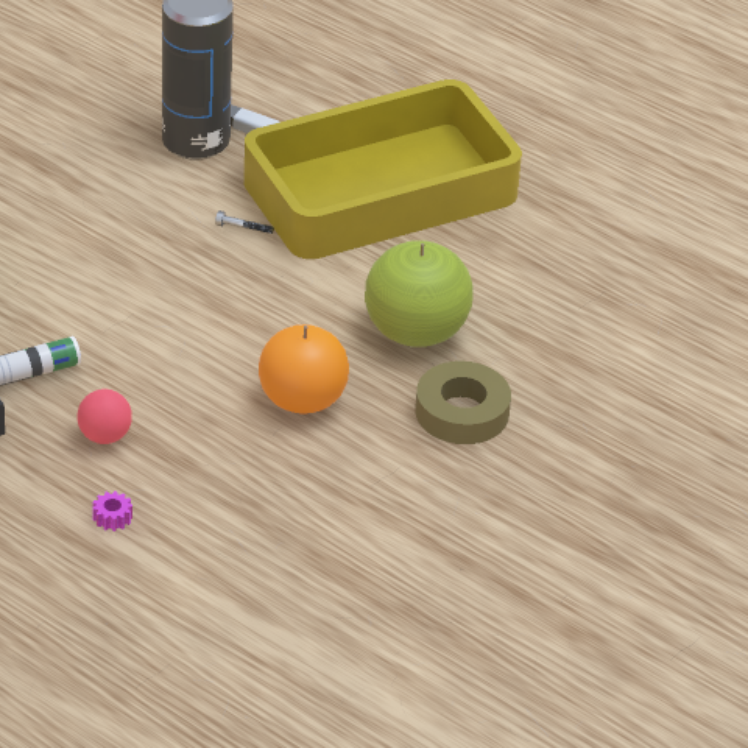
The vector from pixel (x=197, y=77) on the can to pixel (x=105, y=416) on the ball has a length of 33 cm.
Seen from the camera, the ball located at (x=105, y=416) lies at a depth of 218 cm.
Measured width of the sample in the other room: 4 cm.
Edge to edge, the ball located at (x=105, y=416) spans 4 cm.
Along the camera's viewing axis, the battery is 224 cm out.
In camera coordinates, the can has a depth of 238 cm.
